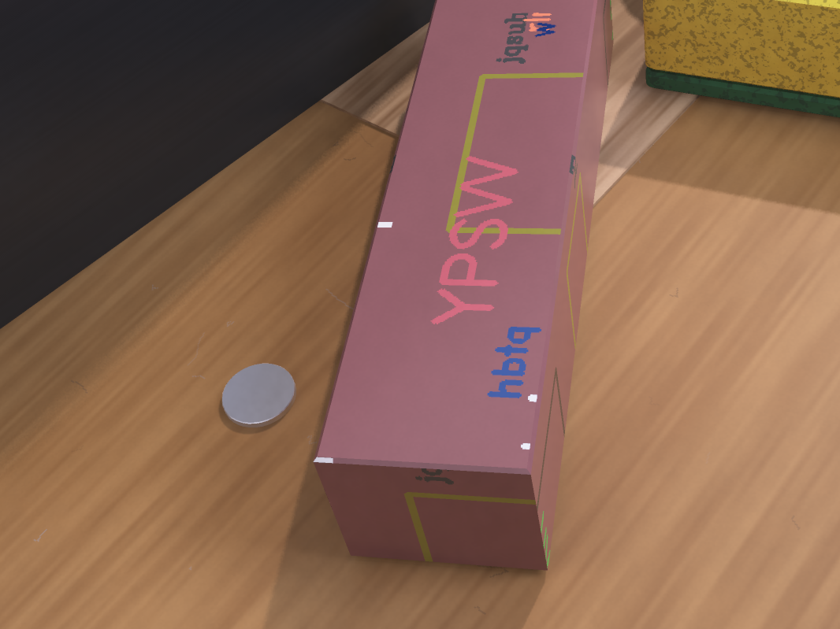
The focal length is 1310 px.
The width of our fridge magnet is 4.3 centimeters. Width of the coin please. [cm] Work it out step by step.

Depth ≈ 32.3 cm
Edge pixels: (225, 410), (293, 380)
Span in the image = √((293 - 225)² + (410 - 380)²) = 74 px
Real span = depth × span in the image / focal length = 32.3 × 74 / 1310 = 1.8 cm
